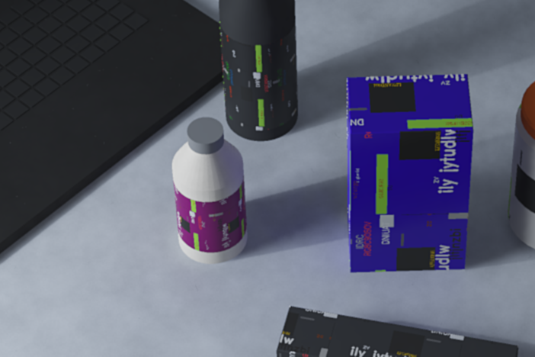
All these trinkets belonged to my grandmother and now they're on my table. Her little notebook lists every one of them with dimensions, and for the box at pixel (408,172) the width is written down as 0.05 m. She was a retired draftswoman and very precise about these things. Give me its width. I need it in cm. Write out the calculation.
Physical span ≈ 5.0 cm (as stated)
There's nothing to calculate: the width is 5.0 cm.
